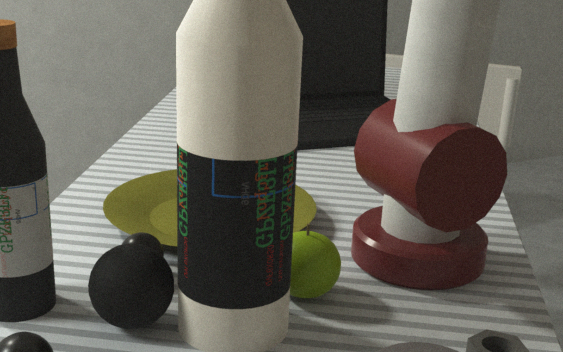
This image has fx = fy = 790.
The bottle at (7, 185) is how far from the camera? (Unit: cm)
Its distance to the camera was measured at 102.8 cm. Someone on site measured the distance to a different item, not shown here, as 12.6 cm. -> 102.8 cm.
